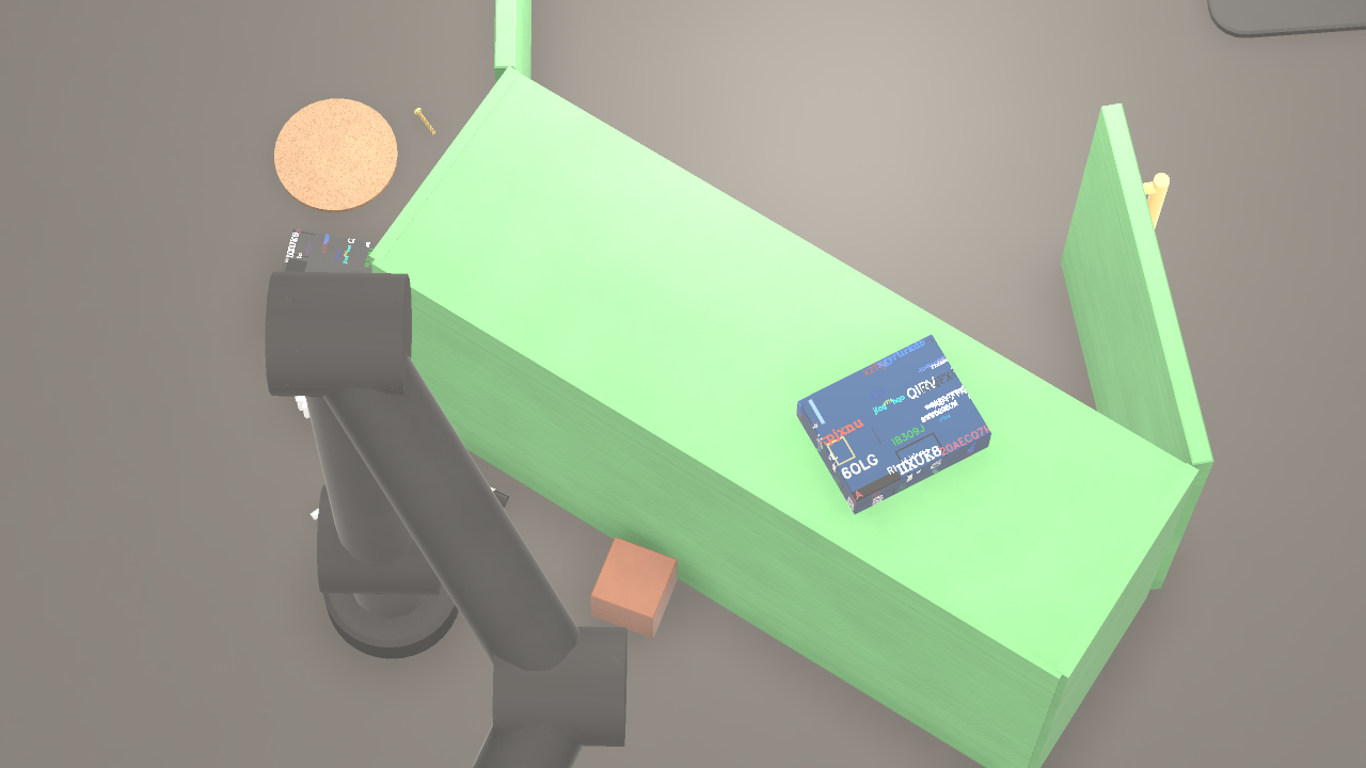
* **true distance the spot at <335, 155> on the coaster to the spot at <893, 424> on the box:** 0.6 metres
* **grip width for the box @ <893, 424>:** 0.1 metres
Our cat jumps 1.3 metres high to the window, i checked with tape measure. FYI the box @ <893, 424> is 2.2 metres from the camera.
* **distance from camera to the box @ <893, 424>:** 2.2 metres
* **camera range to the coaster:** 2.6 metres
